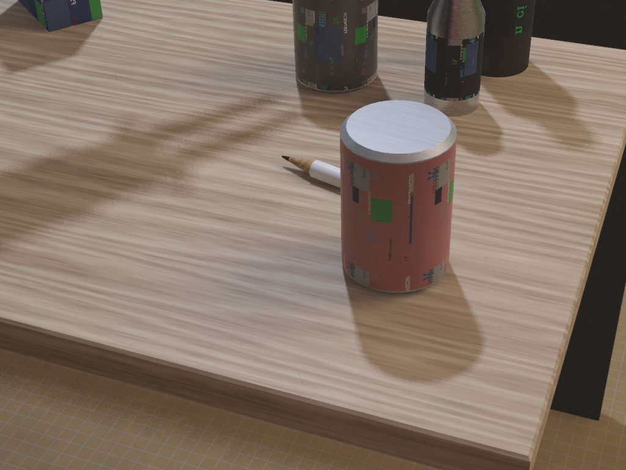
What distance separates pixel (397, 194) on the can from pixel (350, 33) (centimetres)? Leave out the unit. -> 28
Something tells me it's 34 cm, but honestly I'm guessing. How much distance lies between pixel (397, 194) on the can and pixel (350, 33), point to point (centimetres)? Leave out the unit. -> 28
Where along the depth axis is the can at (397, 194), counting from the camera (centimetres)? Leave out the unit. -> 64.8
